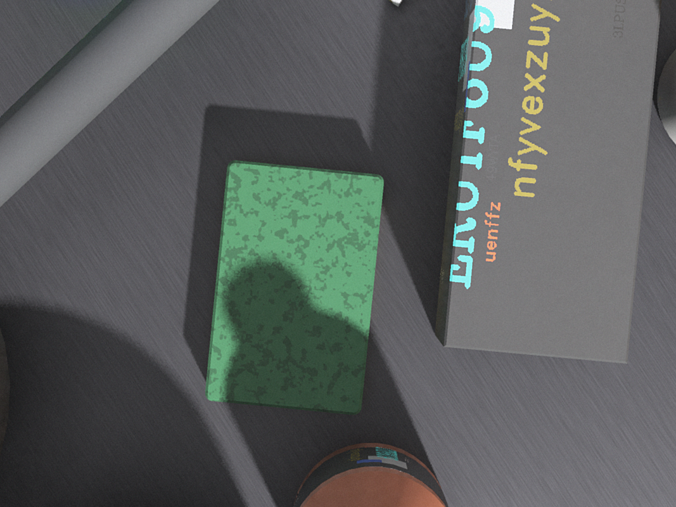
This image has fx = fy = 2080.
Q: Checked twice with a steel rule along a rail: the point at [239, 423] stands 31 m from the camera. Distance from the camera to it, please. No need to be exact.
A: That 31 m doesn't fit this picture. I'd estimate 31 in.
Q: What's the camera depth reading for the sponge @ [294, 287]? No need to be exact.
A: Approx. 30 in
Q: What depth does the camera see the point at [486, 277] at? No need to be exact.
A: Approx. 28 in
